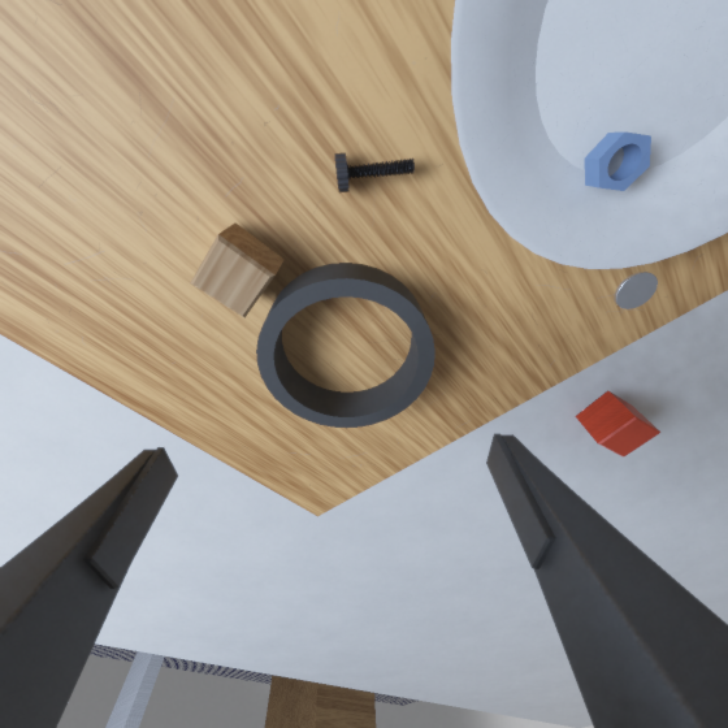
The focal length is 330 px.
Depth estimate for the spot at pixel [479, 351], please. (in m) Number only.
0.199

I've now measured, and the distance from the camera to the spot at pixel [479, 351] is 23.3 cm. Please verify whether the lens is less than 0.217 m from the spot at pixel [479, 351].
No

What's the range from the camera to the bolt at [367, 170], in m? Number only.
0.158

